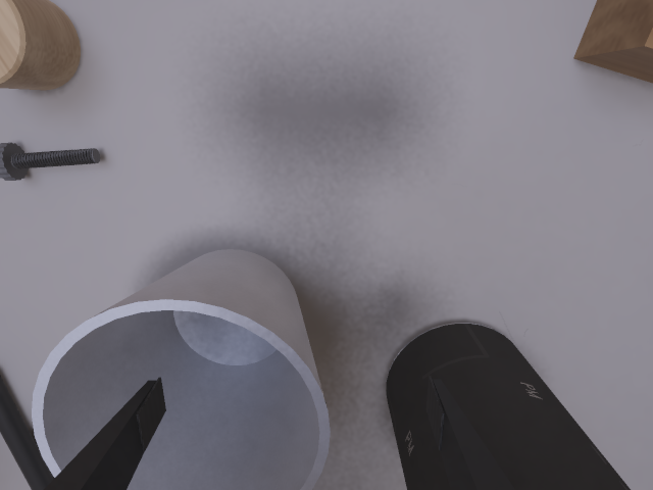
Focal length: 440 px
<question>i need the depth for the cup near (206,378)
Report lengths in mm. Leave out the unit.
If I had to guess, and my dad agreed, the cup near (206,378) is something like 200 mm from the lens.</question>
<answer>193</answer>
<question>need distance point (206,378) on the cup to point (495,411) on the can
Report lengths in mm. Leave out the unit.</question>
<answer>119</answer>
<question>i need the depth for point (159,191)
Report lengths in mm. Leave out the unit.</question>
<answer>182</answer>
